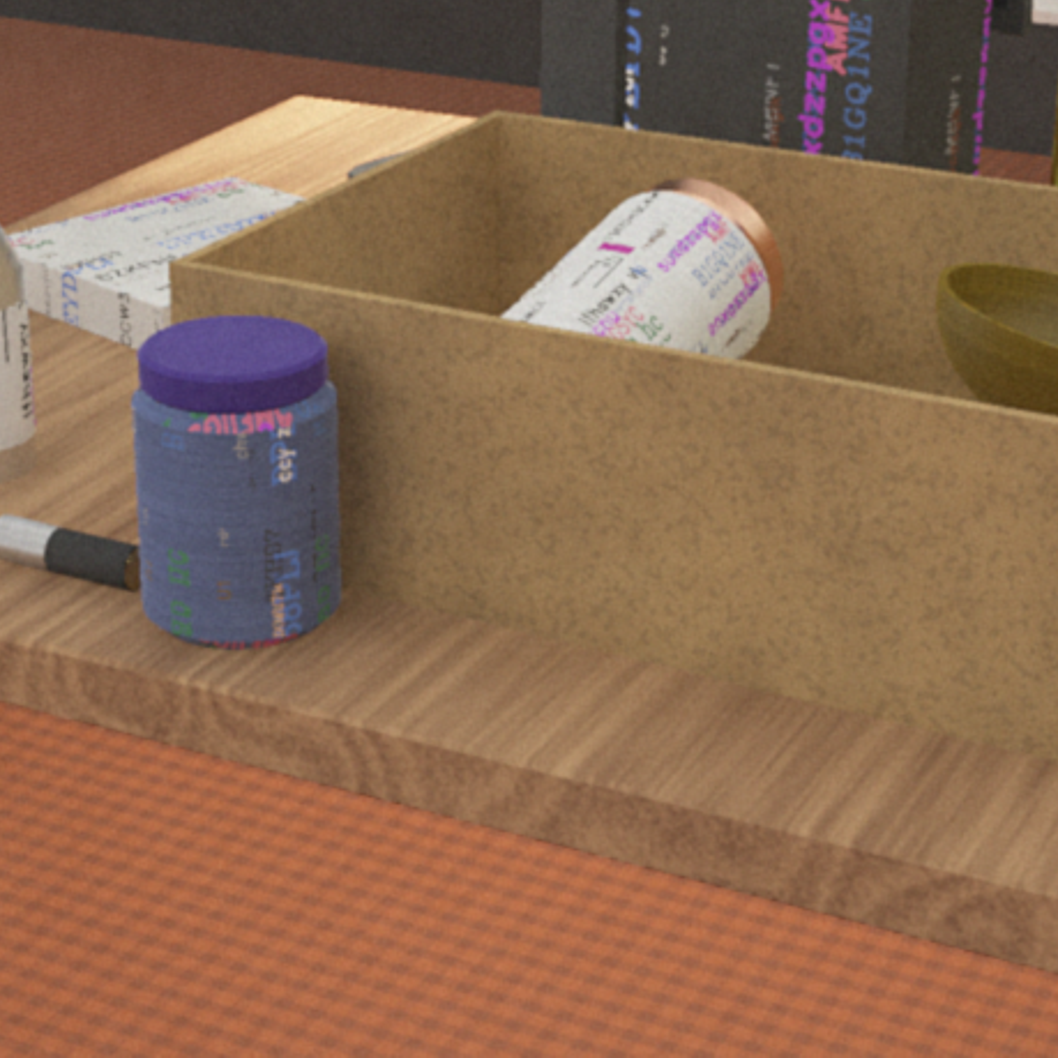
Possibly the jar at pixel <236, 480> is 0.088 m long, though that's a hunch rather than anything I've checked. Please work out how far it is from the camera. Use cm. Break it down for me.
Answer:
True span ≈ 12.4 cm
Edge pixels: (229, 316), (246, 649)
Apparent span = √((246 − 229)² + (649 − 316)²) = 333 px
Focal length ≈ 2680 px
Distance from the camera = focal length × true span / apparent span = 2680 × 12.4 / 333 = 99.8 cm
